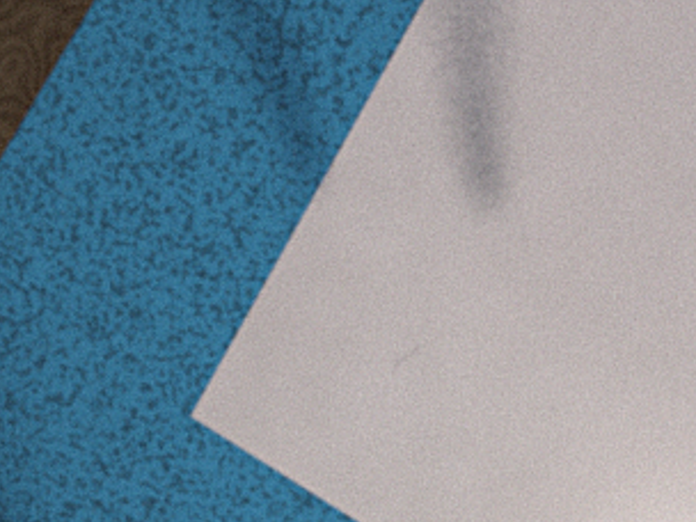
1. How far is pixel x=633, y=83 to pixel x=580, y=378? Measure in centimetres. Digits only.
8.8
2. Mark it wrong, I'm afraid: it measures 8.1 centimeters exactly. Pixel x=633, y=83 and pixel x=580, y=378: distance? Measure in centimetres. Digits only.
8.1
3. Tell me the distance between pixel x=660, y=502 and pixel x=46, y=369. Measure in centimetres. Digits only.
18.7
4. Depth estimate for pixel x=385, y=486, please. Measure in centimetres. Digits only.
22.6
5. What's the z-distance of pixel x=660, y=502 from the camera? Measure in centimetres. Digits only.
20.4
